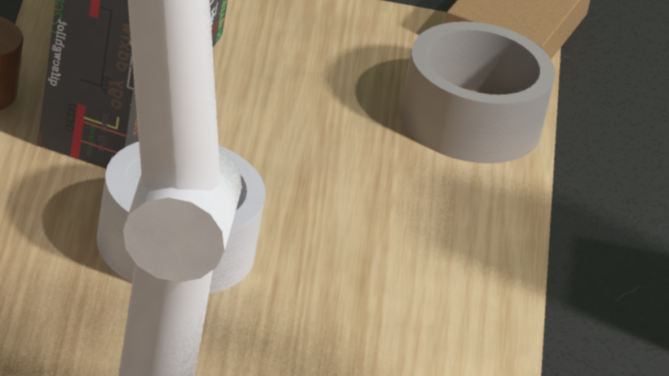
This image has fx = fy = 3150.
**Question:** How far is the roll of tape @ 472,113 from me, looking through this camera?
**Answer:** 205 cm

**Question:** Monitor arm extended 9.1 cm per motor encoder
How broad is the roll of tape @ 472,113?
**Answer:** 9 cm

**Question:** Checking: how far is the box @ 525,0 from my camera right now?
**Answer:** 219 cm

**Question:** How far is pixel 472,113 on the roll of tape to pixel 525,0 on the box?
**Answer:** 17 cm

